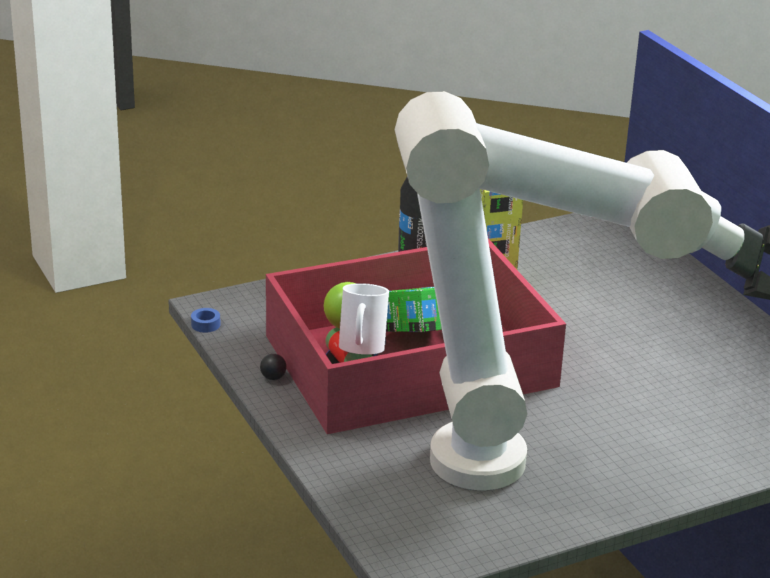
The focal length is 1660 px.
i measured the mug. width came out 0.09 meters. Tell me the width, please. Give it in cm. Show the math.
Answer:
Physical span = 9.0 cm (from the question)
Answer: 9.0 cm
